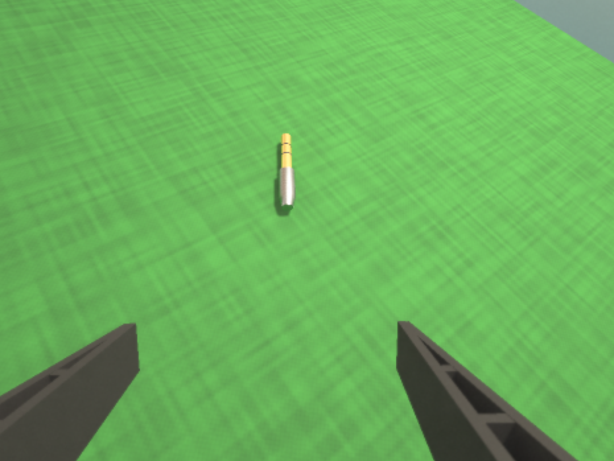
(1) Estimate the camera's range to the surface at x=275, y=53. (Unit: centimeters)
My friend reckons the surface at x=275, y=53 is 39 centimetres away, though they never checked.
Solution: Around 30 centimetres.
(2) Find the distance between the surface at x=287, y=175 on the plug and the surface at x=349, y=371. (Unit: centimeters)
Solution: Roughly 11 centimetres in a straight line.
